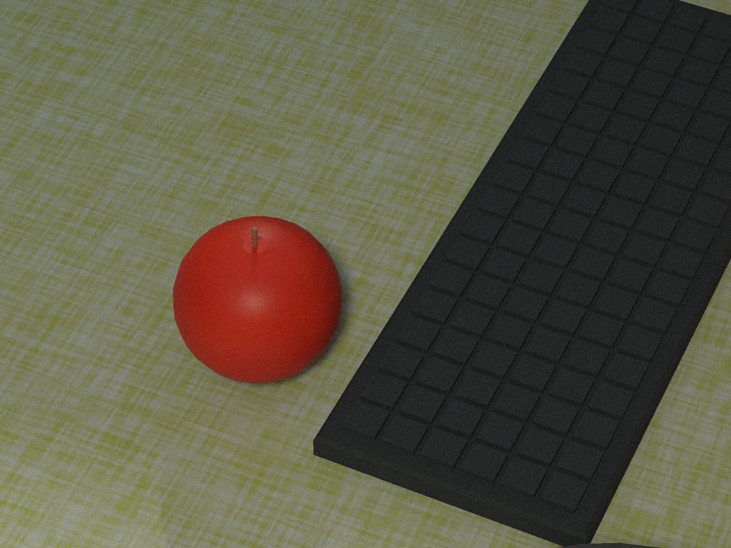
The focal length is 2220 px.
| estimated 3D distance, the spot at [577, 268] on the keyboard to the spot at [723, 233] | 0.077 metres |
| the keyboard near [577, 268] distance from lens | 1.052 metres |
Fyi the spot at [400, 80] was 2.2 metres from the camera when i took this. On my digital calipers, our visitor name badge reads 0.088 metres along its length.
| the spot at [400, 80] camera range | 2.2 metres |
